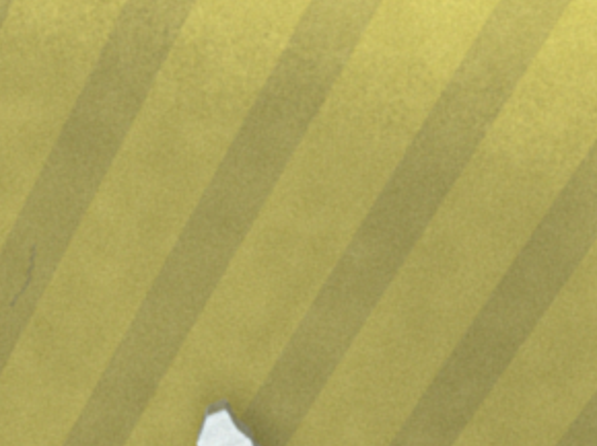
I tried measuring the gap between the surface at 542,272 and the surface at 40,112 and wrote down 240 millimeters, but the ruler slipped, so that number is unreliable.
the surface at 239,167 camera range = 135 millimeters
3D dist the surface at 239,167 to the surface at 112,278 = 20 millimeters
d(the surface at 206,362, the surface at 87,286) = 17 millimeters
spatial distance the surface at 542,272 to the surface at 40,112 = 59 millimeters
